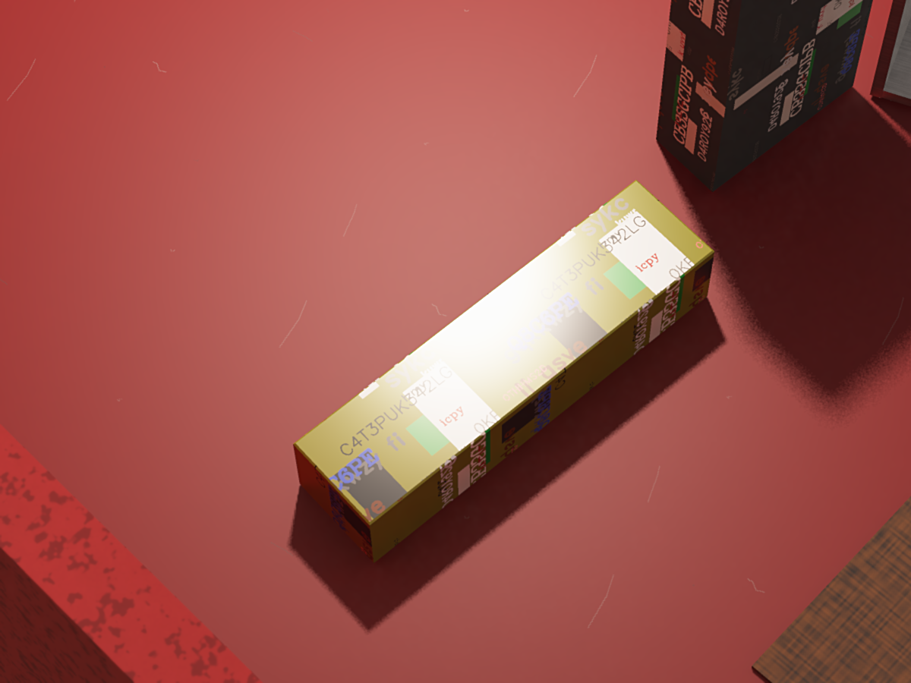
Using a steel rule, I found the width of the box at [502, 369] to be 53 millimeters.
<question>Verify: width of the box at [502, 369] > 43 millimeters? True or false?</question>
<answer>True.</answer>
